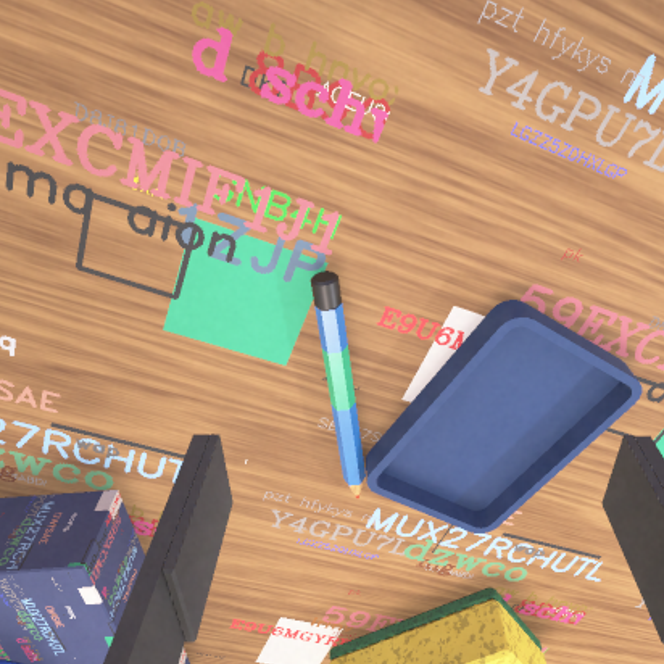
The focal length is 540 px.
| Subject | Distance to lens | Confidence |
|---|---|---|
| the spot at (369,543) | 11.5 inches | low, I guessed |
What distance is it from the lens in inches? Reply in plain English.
11.3 inches.
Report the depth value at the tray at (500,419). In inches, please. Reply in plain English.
Depth: 9.2 inches.
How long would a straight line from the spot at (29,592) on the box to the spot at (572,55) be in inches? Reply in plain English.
Straight line: 11.4 inches.
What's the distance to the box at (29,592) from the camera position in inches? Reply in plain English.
Looks like 9.5 inches.
